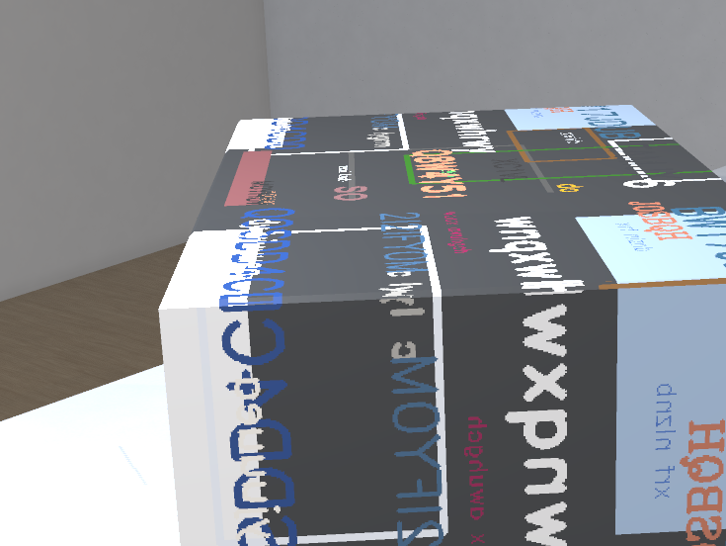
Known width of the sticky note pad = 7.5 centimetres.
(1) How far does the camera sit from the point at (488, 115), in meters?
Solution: 0.334 meters
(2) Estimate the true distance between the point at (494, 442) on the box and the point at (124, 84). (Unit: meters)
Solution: 3.892 meters
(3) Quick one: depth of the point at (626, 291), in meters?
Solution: 0.196 meters
